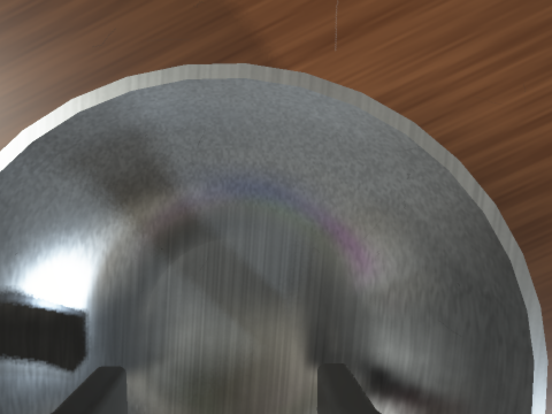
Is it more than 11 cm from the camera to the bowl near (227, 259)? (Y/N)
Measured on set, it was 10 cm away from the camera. N
